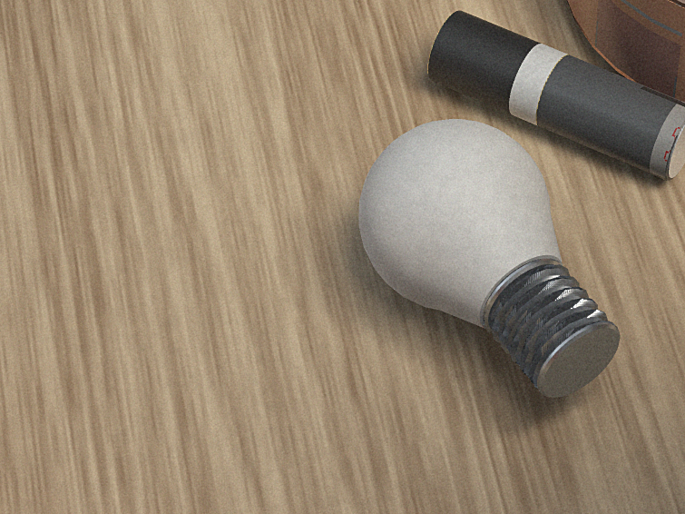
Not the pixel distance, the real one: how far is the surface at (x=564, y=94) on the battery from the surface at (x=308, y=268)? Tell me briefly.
They're about 0.056 meters apart.
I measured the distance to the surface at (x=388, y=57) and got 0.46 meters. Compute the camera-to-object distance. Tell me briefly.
Using the given value, 0.46 meters.
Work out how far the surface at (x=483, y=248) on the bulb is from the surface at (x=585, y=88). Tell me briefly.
It comes to 0.056 meters.
